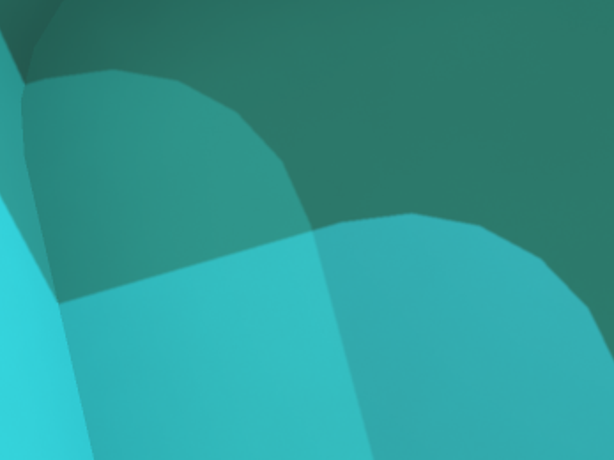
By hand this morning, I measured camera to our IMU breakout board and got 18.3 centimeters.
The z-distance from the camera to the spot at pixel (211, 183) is 24.7 centimeters.
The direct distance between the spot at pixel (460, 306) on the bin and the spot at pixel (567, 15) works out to 6.9 centimeters.
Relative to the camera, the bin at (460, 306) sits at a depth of 23.1 centimeters.
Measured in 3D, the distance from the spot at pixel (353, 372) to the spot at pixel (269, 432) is 2.2 centimeters.
